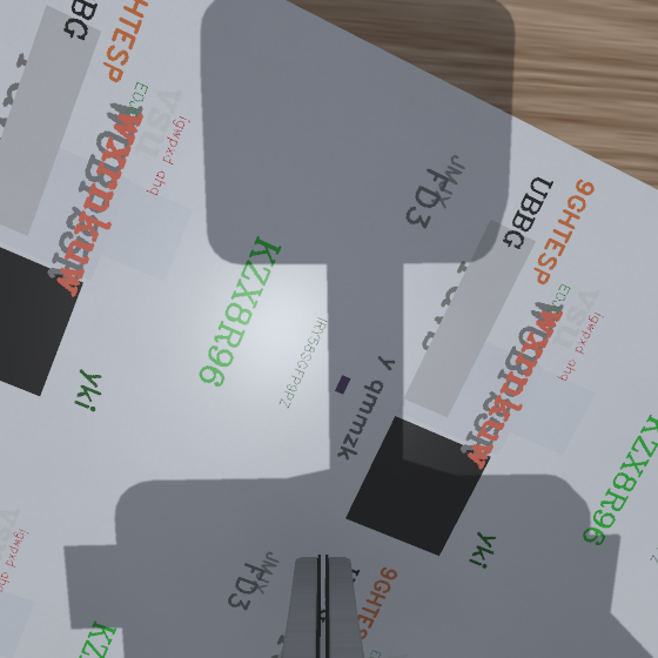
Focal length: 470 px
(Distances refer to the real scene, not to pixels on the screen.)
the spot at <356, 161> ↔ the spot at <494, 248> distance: 0.035 m.
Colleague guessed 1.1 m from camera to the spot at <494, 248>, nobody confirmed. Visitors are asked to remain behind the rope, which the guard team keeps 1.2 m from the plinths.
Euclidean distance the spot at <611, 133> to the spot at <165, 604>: 0.145 m.
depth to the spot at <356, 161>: 0.098 m.
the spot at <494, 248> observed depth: 0.102 m.
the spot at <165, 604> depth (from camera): 0.111 m.
